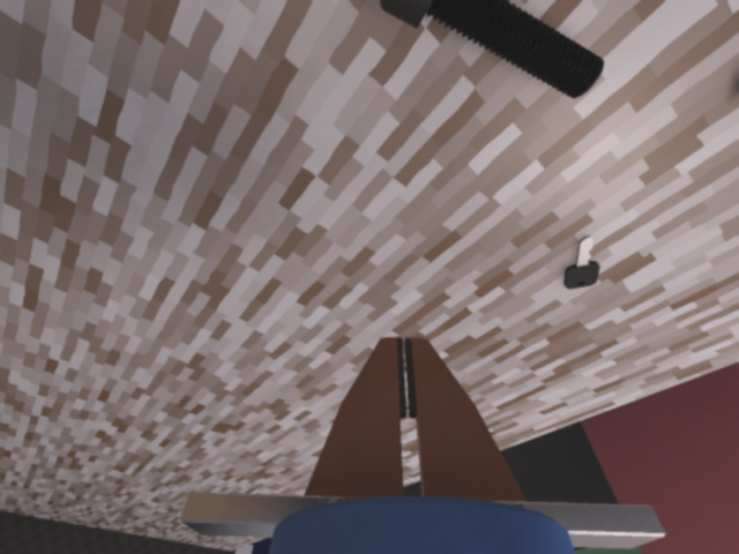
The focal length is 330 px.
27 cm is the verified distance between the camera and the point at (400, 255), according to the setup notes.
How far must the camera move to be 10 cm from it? 17 cm
